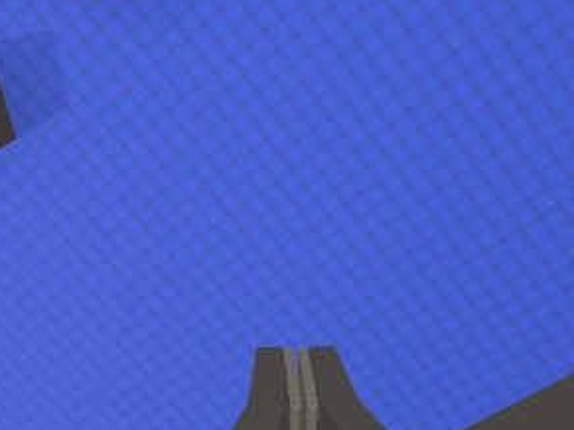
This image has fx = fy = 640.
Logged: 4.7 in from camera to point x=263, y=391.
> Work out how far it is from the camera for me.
4.7 in.
